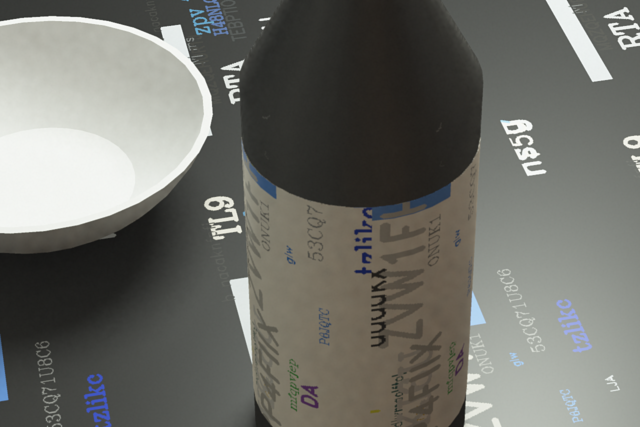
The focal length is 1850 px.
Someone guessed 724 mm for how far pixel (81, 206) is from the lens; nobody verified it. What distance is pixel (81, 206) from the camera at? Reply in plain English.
About 649 mm.
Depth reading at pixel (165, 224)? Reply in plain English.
Its depth is about 648 mm.
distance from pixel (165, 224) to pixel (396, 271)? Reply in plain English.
Around 169 mm.
